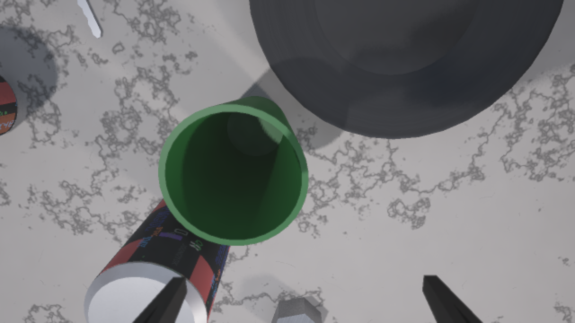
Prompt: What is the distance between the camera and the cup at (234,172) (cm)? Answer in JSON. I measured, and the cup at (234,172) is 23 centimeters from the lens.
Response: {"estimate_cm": 23}

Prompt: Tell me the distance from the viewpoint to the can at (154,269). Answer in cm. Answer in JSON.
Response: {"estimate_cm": 14.5}

